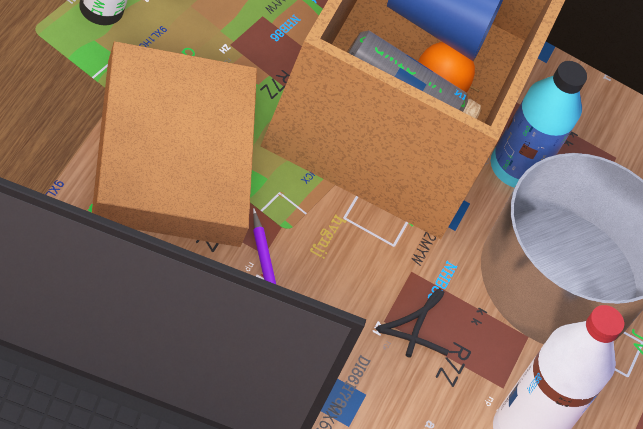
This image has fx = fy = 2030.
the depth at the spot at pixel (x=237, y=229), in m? 1.91 m.
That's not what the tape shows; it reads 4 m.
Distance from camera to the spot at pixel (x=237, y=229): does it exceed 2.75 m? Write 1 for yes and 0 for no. 1
